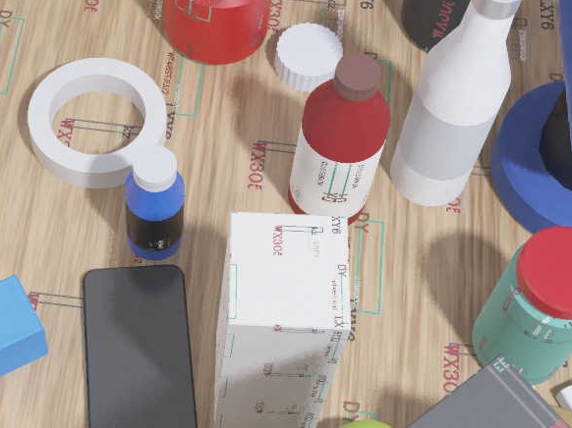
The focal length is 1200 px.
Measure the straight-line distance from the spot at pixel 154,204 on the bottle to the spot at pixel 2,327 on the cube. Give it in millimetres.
134
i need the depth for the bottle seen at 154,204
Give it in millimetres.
833
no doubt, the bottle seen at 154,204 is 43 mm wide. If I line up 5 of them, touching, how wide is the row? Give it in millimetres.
215
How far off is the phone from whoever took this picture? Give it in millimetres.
894
